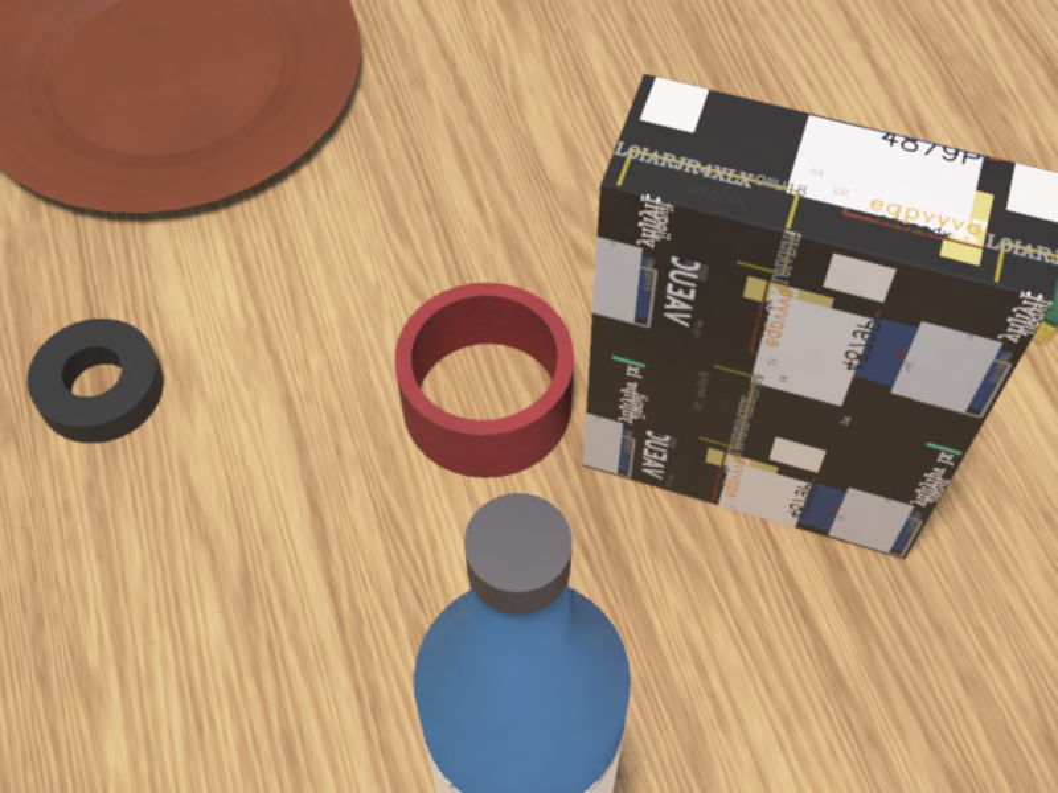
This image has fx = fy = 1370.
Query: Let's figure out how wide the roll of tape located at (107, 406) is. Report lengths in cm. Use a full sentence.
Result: In reality, the roll of tape located at (107, 406) is 6.8 cm wide.
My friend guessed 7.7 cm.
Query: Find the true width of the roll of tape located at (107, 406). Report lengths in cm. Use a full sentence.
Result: Edge to edge, the roll of tape located at (107, 406) spans 6.8 cm.
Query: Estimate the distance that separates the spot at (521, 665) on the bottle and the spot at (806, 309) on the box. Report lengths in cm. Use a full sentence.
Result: Taking depth into account, the spot at (521, 665) on the bottle and the spot at (806, 309) on the box are 20.9 cm apart.
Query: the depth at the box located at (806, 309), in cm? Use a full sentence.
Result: The box located at (806, 309) is at a depth of 55.2 cm.
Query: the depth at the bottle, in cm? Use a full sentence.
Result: Along the camera's viewing axis, the bottle is 42.1 cm out.
